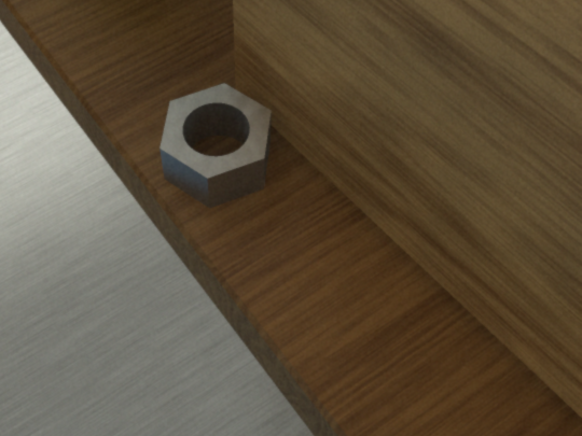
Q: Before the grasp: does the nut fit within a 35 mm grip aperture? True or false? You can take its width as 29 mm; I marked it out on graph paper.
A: True.
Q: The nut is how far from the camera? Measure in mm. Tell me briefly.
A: 260 mm from the camera.
